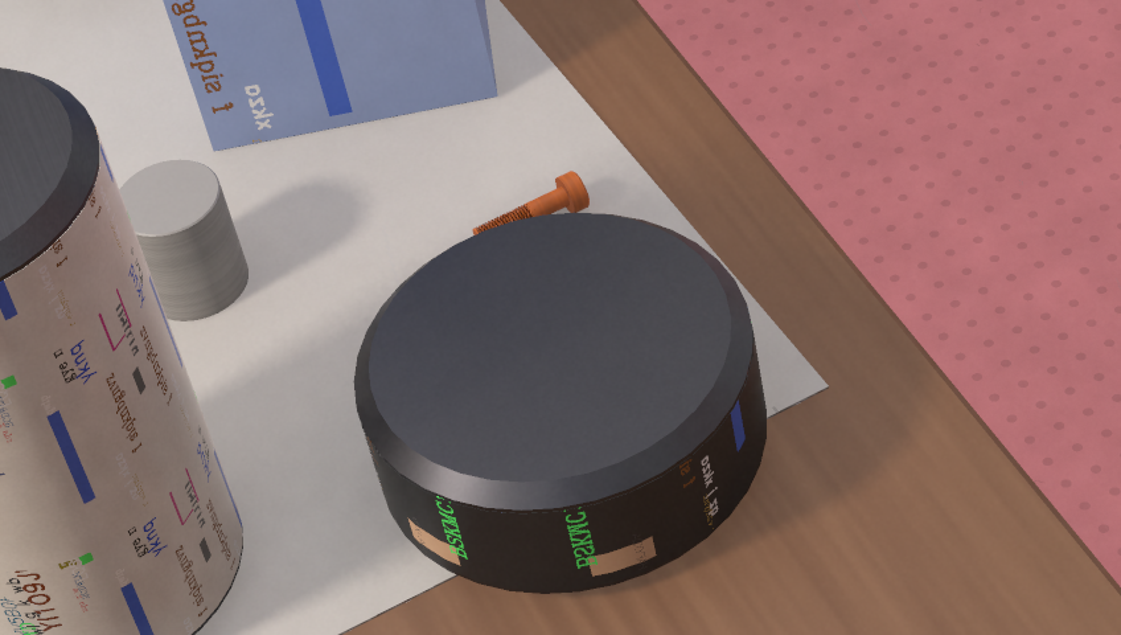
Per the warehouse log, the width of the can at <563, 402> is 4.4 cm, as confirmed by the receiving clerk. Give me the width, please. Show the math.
Real span = 4.4 cm (as stated)
So the width is 4.4 cm.
